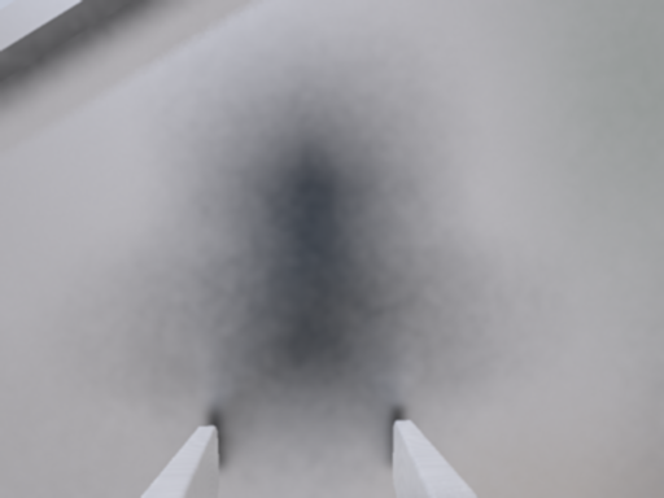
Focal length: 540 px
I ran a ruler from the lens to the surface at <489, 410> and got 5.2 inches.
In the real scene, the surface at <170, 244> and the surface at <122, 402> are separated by 1.6 inches, point to point.
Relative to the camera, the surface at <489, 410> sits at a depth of 5.2 inches.
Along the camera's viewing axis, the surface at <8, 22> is 4 inches out.
